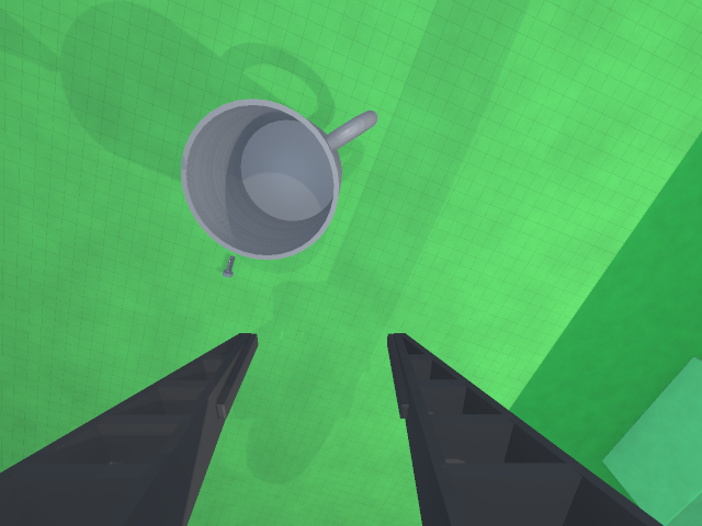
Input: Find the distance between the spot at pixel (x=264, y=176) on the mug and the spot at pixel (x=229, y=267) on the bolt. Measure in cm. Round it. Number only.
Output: 9
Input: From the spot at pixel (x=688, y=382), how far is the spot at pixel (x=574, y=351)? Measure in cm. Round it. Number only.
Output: 47
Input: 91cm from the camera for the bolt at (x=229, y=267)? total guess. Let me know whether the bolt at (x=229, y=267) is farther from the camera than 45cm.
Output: no
